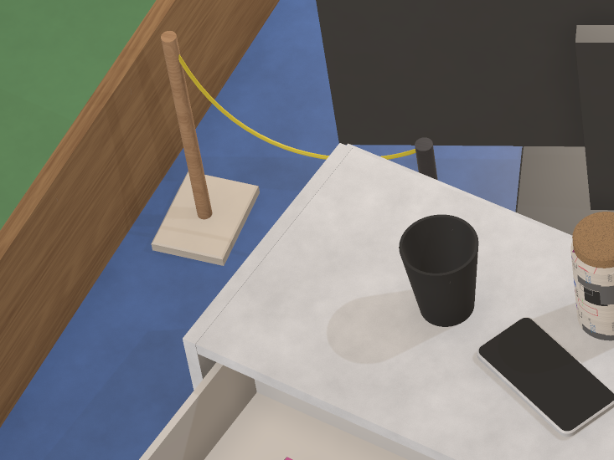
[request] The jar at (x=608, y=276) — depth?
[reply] Roughly 3.87 meters
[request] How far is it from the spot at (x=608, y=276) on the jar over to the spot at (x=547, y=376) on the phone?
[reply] Roughly 0.12 meters
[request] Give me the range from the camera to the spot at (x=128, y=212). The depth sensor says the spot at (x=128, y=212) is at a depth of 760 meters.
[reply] 760 meters can't be right. It looks like about 4.48 meters.
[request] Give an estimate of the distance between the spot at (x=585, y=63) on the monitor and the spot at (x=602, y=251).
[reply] Roughly 0.43 meters
